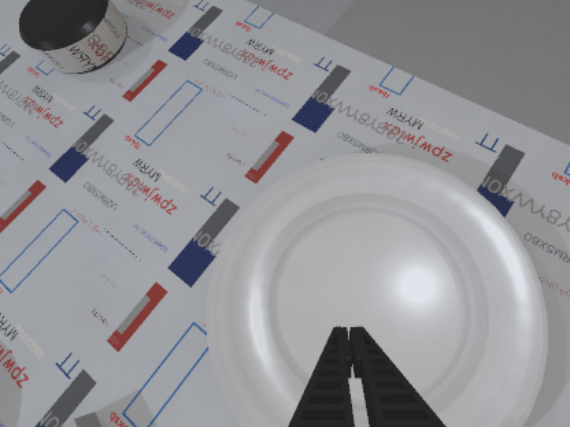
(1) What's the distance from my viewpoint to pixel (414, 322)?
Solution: 180 mm.
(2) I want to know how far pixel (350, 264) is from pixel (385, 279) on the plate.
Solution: 25 mm.
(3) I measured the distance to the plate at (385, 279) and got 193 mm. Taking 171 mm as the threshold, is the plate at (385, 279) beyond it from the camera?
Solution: Yes.
